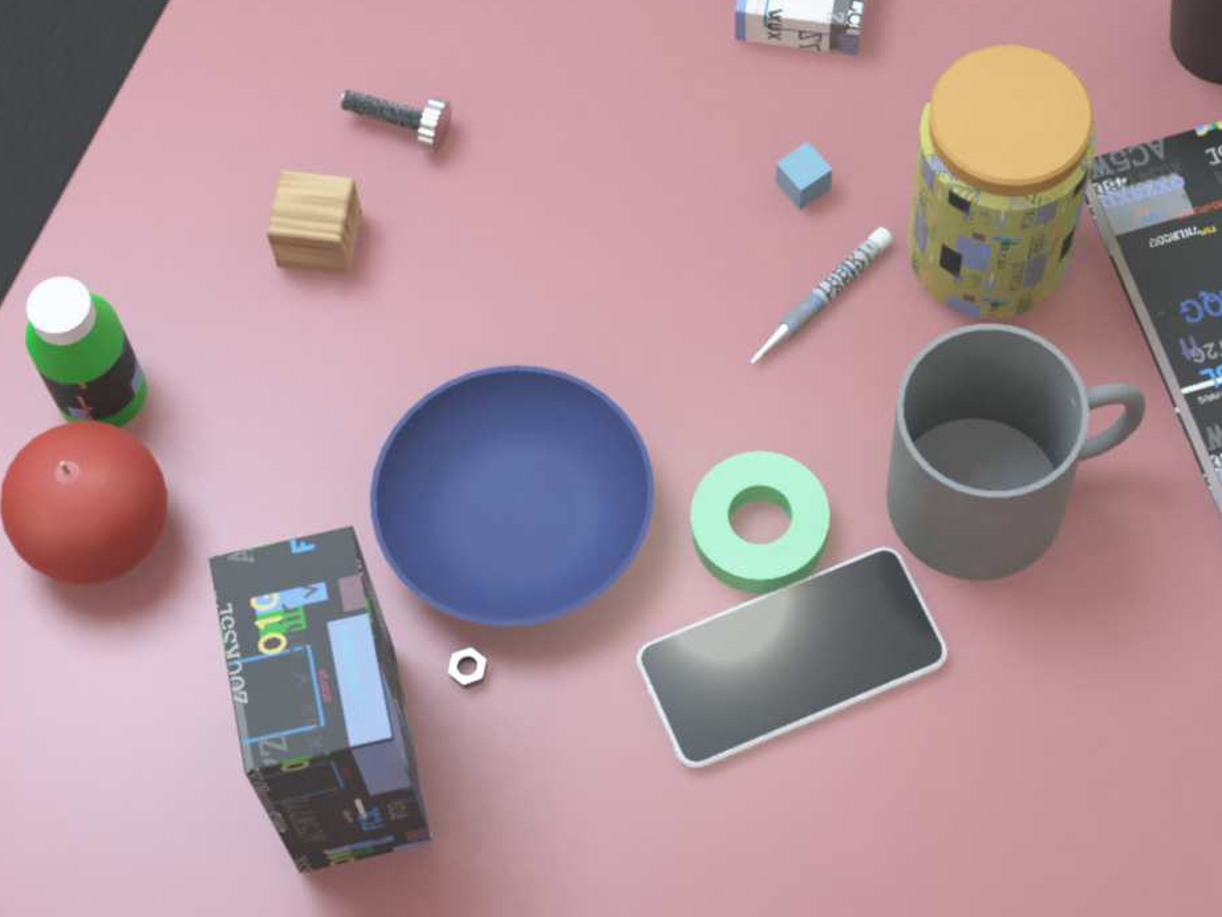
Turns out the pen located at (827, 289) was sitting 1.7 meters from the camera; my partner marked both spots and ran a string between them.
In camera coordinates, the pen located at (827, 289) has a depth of 1.7 meters.
